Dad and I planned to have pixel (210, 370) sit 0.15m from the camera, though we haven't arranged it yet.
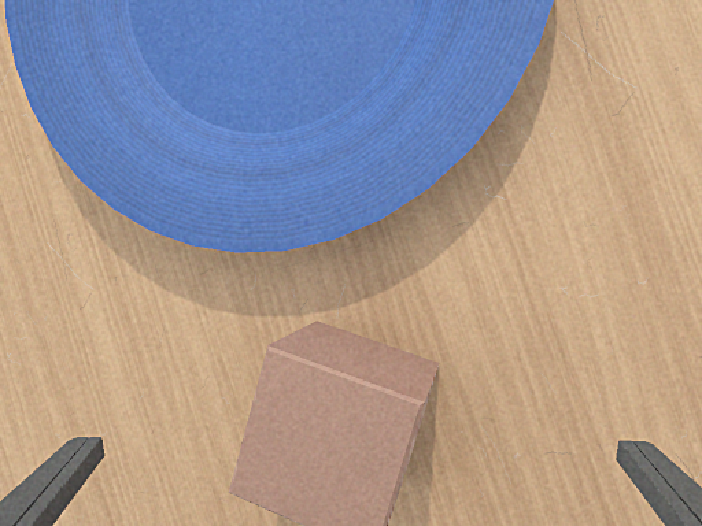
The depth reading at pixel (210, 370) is 0.19m.
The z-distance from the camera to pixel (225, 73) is 0.18m.
